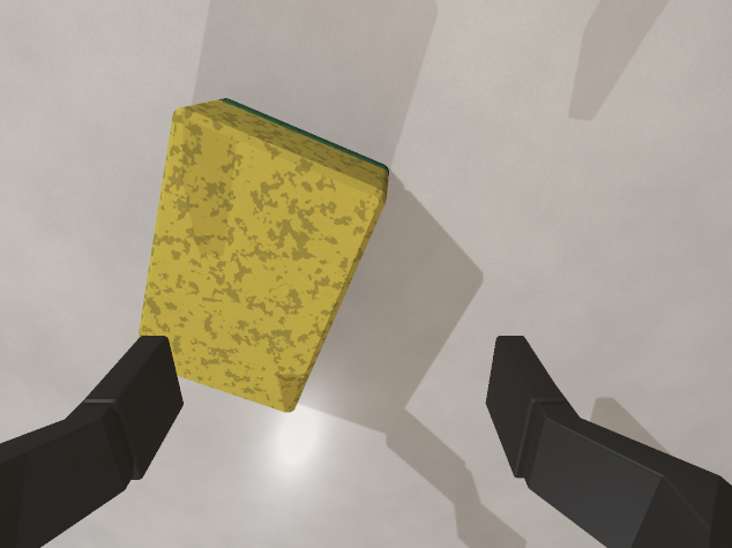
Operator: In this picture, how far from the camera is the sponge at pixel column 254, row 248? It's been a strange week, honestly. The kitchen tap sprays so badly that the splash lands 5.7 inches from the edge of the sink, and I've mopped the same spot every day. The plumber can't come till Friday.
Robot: About 5 inches from the camera.
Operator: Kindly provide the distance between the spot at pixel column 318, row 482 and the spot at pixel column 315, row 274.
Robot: Just about 6 inches.
